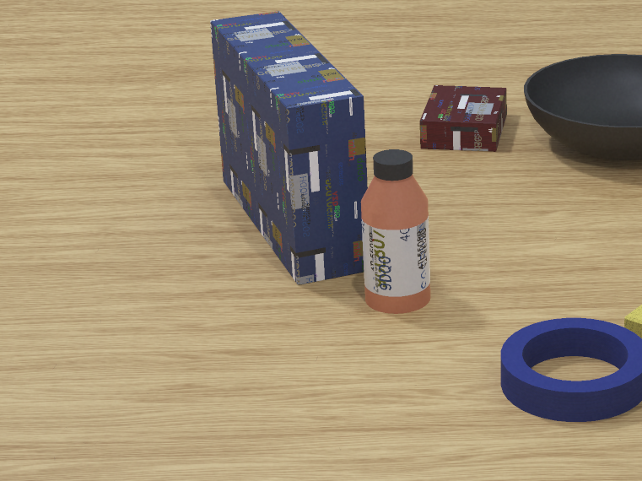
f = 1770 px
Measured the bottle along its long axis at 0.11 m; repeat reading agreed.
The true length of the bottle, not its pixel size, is 0.11 m.
